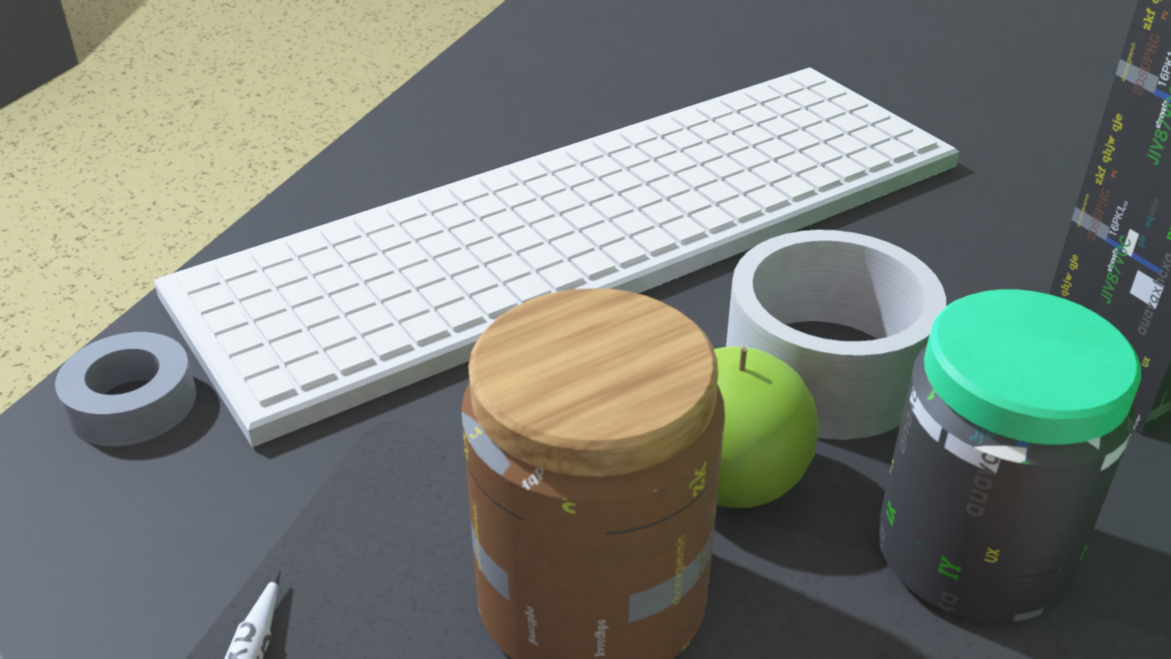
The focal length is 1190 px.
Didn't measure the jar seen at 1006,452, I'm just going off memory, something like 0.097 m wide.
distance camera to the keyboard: 0.614 m
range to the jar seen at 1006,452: 0.389 m
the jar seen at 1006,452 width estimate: 0.072 m
